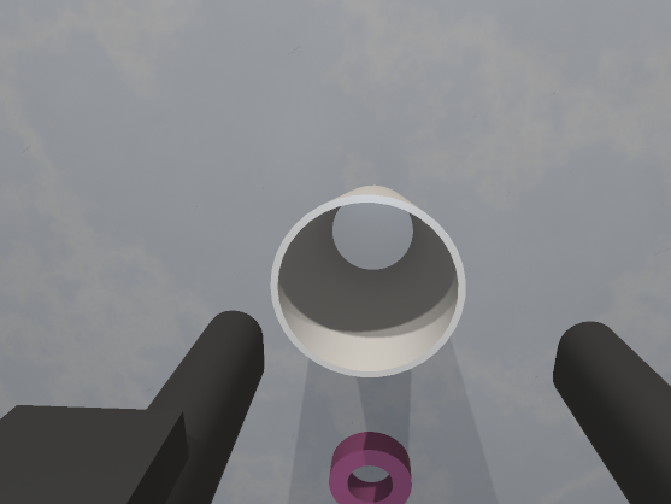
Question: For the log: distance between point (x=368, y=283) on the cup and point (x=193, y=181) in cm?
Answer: The direct distance between point (x=368, y=283) on the cup and point (x=193, y=181) works out to 12.5 cm.

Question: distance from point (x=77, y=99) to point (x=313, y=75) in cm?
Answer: The segment joining point (x=77, y=99) and point (x=313, y=75) has a length of 14.2 cm.

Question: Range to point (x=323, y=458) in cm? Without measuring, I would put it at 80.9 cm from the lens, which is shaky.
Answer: The range from the camera to point (x=323, y=458) is 34.1 cm.

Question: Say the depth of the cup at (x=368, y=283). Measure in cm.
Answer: Along the camera's viewing axis, the cup at (x=368, y=283) is 27.3 cm out.

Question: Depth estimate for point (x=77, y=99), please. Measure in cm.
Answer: The range from the camera to point (x=77, y=99) is 28.4 cm.

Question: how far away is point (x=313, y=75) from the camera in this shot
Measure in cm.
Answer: The depth of point (x=313, y=75) is 26.6 cm.

